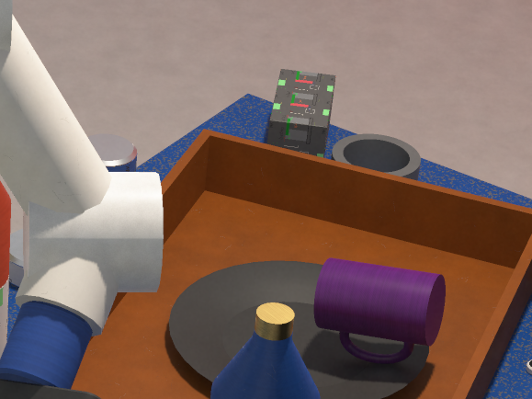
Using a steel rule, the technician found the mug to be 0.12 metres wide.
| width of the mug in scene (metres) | 0.12 |
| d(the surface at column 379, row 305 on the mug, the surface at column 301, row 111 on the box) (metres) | 0.42 |
